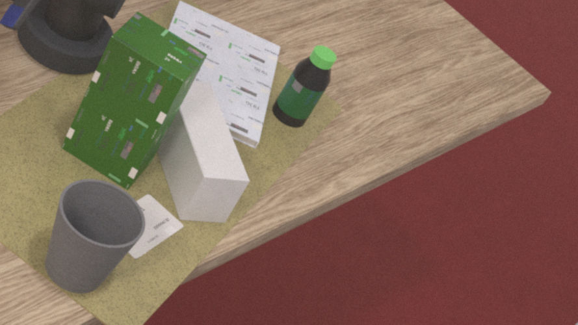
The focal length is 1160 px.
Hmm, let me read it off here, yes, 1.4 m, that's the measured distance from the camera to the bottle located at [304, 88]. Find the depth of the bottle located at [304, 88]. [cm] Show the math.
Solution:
Depth ≈ 140.0 cm, as given
Answer: 140.0 cm
